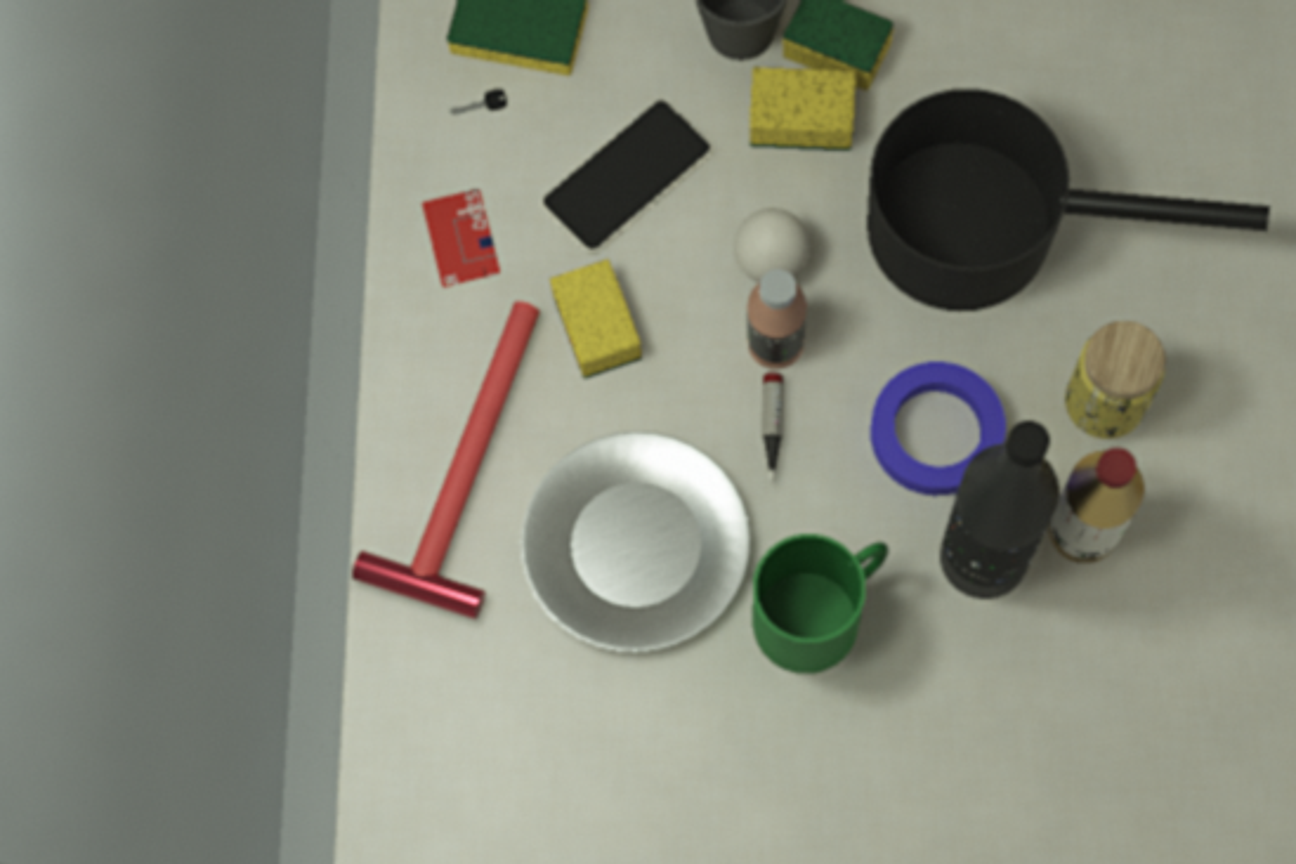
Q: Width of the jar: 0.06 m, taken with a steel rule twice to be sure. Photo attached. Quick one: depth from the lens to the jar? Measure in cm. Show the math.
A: Physical span ≈ 6.0 cm (from the question)
Opposite edges: (1079, 361), (1153, 398)
Span in pixels = sqrt((1153 - 1079)^2 + (398 - 361)^2) = 83 px
Focal length ≈ 2100 px
Depth = focal length * physical span / span in pixels = 2100 * 6.0 / 83 = 151.8 cm
